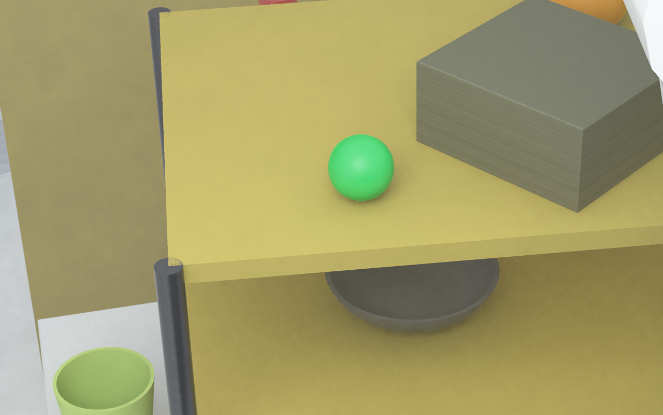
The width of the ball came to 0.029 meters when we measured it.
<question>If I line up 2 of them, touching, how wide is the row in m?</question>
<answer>0.058</answer>
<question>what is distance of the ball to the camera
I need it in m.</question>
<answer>0.731</answer>
